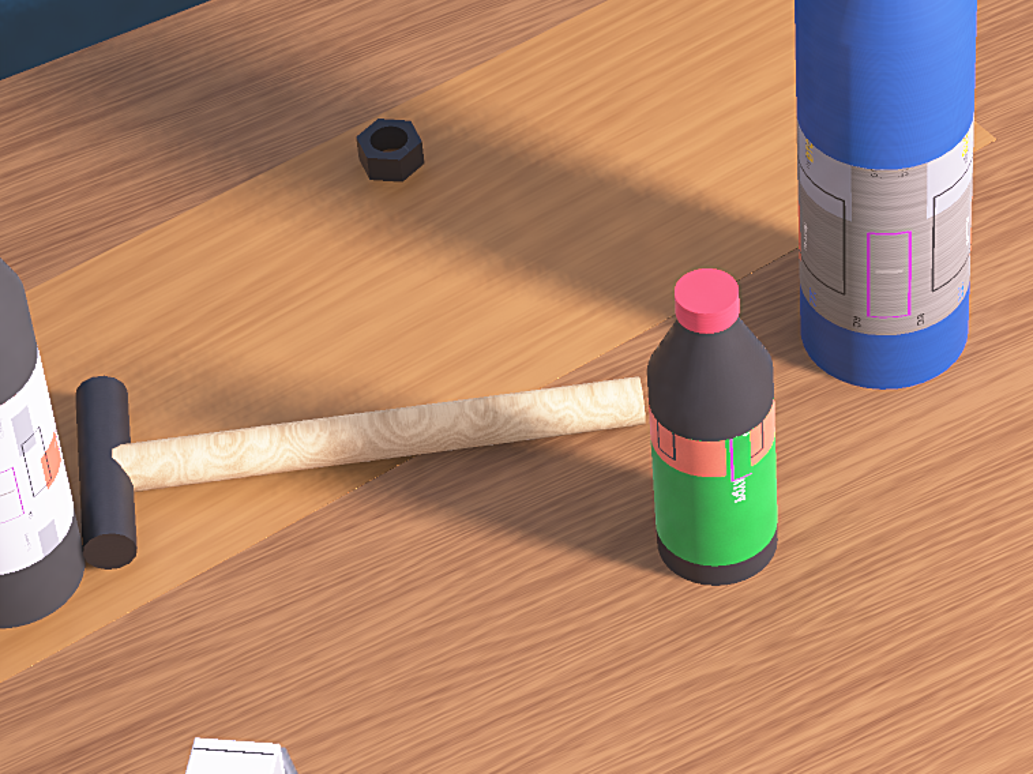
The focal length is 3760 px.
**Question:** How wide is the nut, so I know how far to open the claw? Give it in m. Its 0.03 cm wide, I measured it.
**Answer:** That 0.03 cm doesn't fit this picture. I'd estimate 0.03m.

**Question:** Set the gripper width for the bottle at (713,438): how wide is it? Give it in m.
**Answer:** 0.06m

